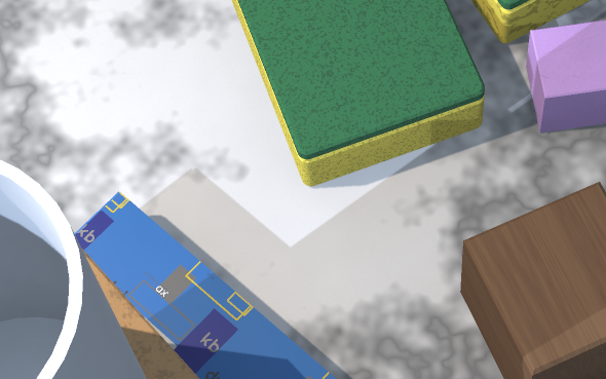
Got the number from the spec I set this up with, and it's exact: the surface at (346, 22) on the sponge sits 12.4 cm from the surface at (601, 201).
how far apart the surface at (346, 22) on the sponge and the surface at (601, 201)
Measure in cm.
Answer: 12.4
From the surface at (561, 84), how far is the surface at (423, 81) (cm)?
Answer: 5.1
